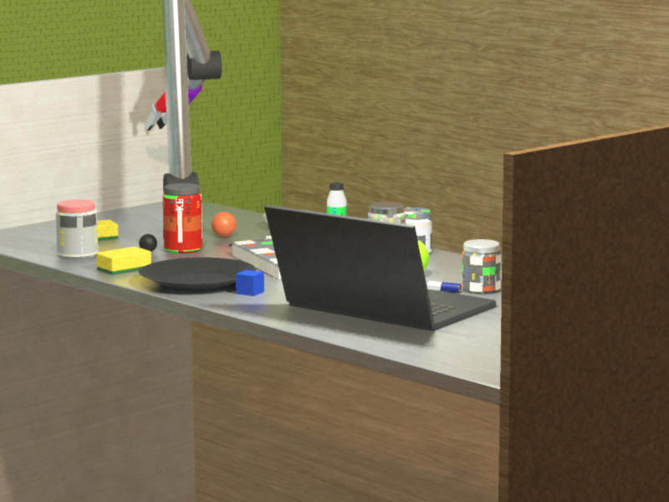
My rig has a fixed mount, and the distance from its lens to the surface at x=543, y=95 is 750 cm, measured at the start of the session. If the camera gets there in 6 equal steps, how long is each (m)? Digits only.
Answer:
1.25
